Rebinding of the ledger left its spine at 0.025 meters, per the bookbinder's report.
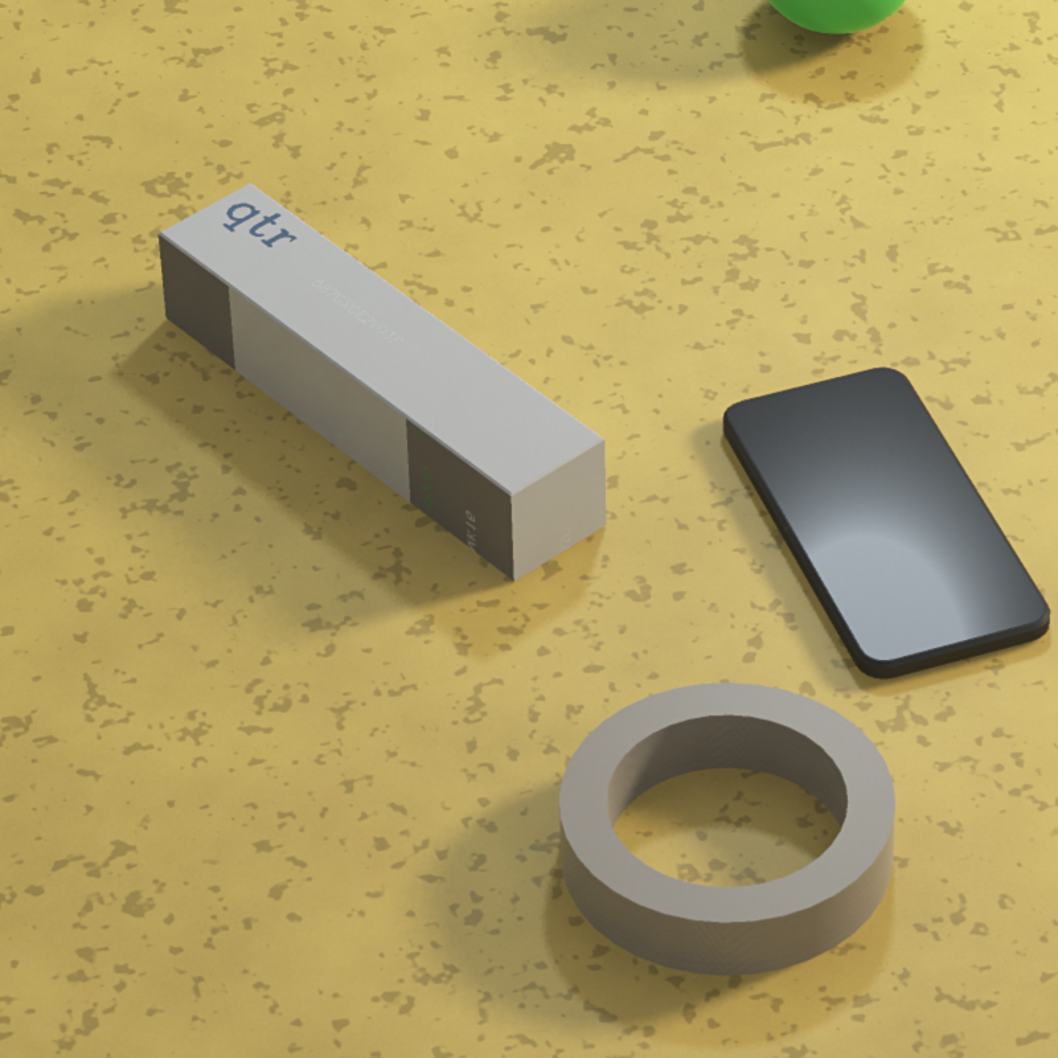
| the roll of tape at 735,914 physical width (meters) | 0.1 |
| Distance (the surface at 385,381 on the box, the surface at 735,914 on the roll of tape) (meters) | 0.3 |
